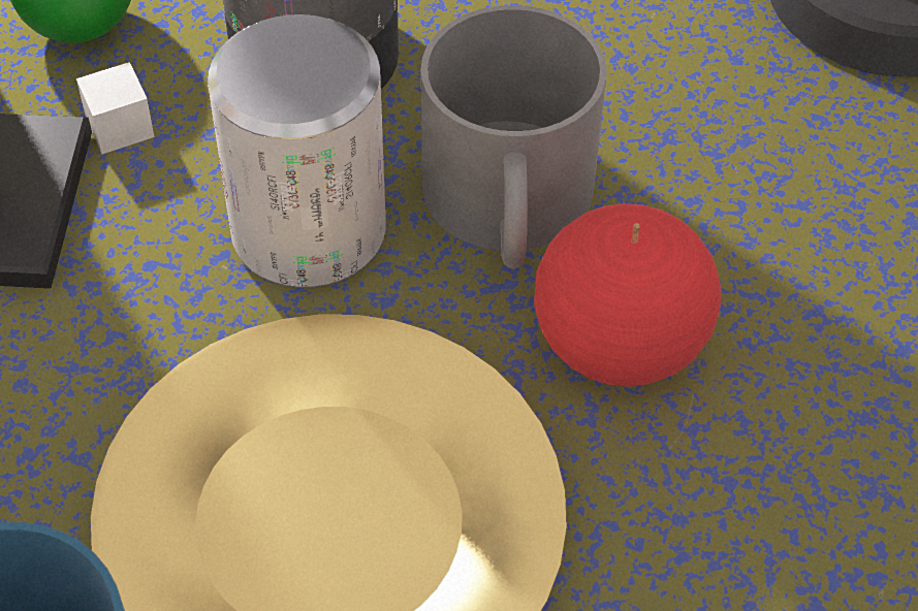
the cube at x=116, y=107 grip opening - 3 centimetres
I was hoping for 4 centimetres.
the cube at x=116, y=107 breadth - 3 centimetres
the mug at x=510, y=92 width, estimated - 8 centimetres
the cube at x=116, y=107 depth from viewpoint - 81 centimetres
